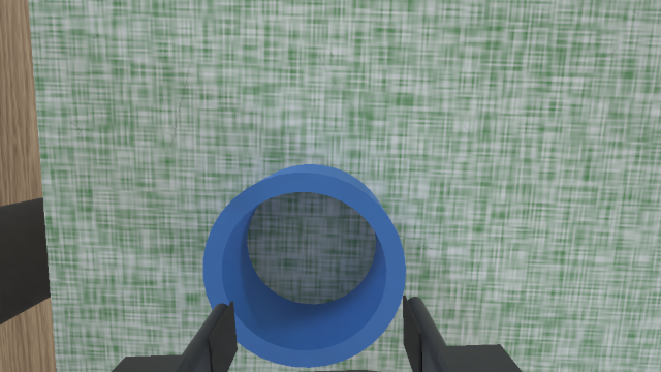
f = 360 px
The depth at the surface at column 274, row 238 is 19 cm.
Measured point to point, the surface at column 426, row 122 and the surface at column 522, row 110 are 4.7 cm apart.
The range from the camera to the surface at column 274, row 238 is 19 cm.
